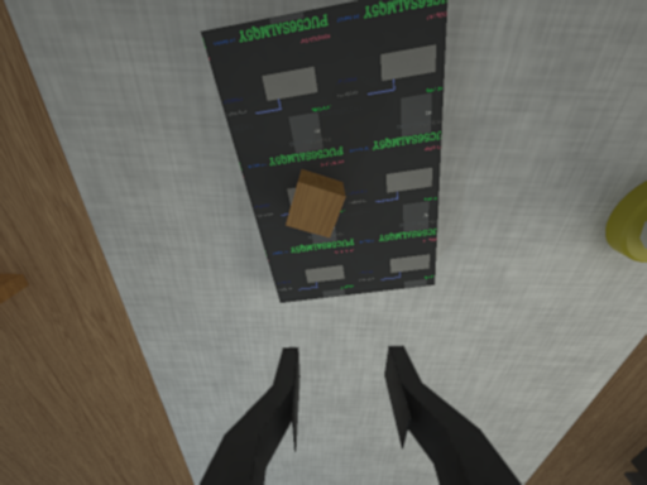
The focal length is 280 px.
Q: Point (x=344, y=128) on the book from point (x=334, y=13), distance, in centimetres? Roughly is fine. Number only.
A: 7
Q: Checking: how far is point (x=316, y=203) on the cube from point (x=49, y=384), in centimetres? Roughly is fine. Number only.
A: 222
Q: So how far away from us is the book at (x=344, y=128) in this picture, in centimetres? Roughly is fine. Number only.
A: 21
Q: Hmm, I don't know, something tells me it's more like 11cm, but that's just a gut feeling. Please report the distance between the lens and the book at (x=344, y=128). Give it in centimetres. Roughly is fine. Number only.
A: 21
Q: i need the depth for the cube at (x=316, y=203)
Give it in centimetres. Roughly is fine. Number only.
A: 21
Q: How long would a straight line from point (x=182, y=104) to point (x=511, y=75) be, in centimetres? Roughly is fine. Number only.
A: 26
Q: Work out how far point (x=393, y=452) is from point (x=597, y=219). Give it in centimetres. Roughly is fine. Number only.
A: 47
